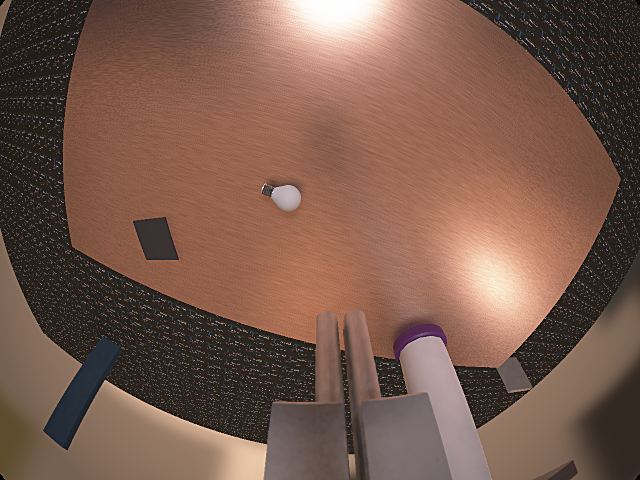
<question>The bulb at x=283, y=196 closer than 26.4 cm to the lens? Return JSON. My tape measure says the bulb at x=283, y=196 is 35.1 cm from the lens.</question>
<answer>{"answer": false}</answer>
